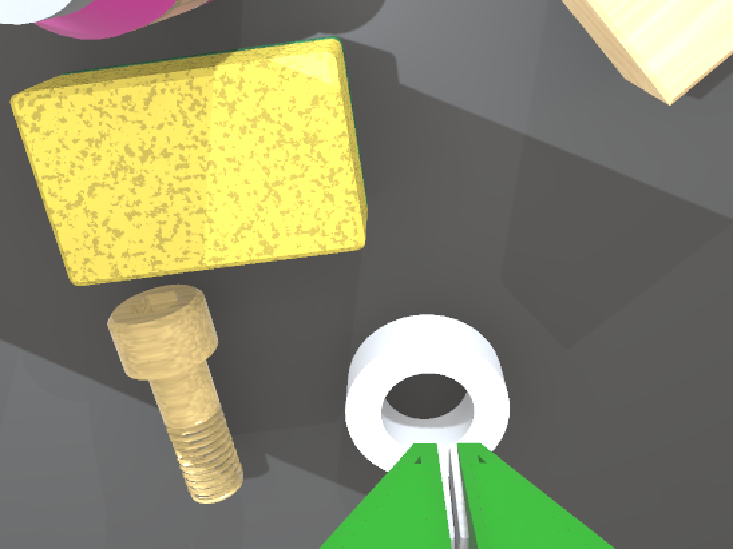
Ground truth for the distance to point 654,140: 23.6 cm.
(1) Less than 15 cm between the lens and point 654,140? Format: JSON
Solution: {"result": false}
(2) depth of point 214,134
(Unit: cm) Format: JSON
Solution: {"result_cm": 20.1}
